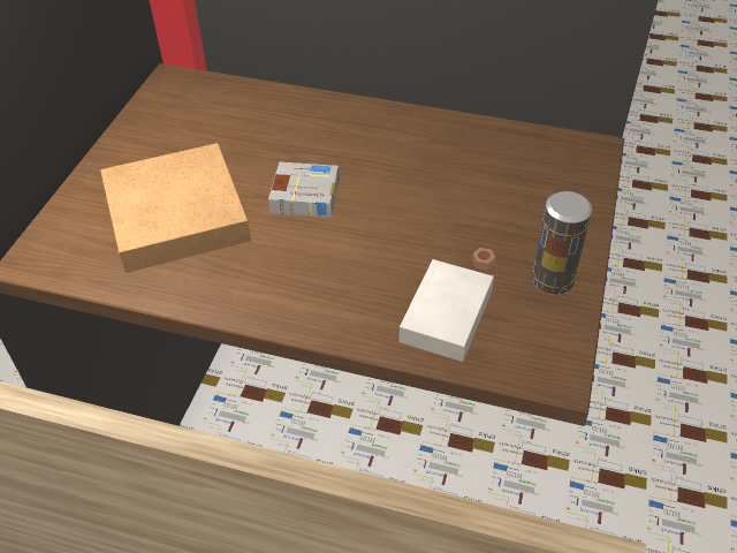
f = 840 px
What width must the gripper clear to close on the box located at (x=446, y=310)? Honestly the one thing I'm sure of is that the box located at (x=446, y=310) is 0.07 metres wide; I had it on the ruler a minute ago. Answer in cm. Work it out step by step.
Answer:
Actual span ≈ 7.0 cm (given)
Answer: 7.0 cm
